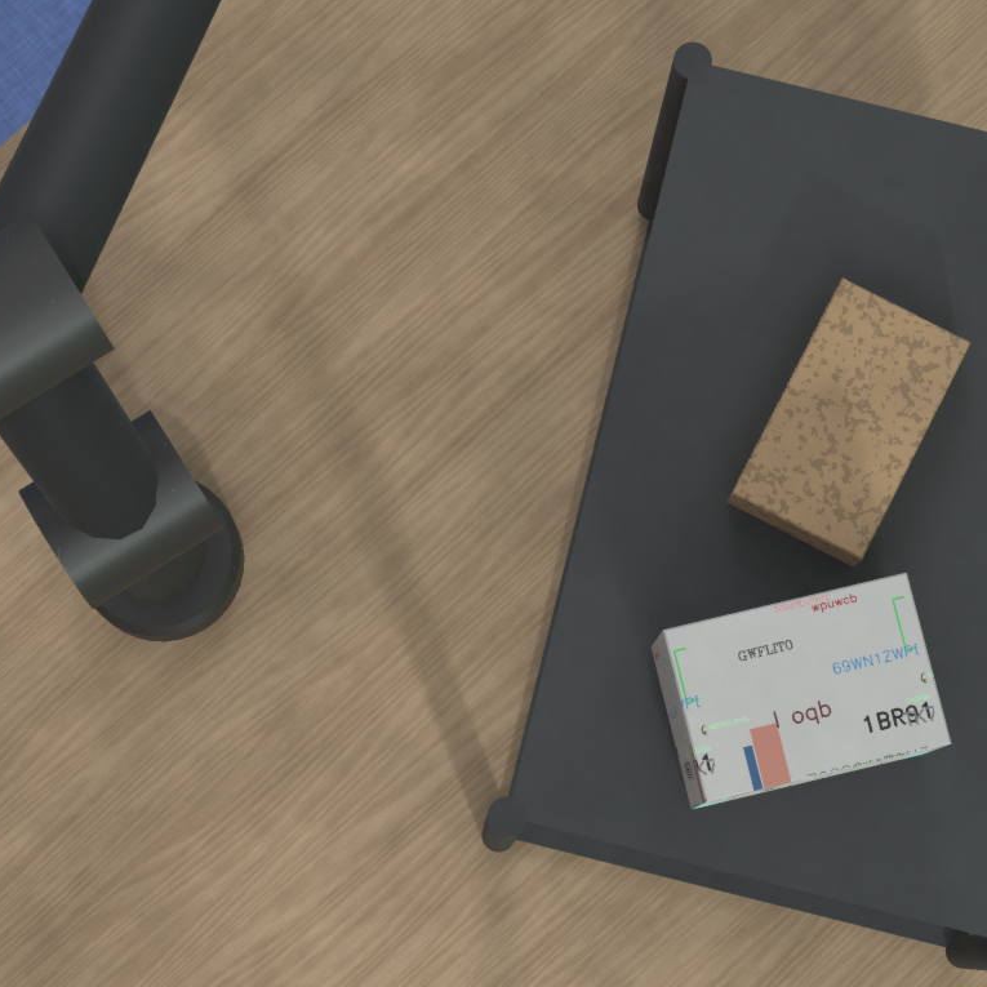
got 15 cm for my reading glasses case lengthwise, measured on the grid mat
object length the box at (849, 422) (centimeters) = 10.8
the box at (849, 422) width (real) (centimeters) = 6
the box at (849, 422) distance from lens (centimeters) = 119.6
